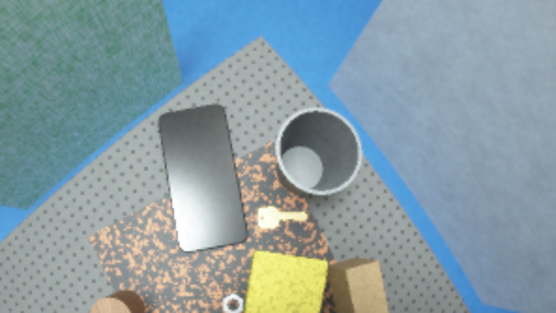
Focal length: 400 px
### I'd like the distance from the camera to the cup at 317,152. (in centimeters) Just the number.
42

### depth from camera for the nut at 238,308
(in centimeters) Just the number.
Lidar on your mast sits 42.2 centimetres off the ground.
37.4

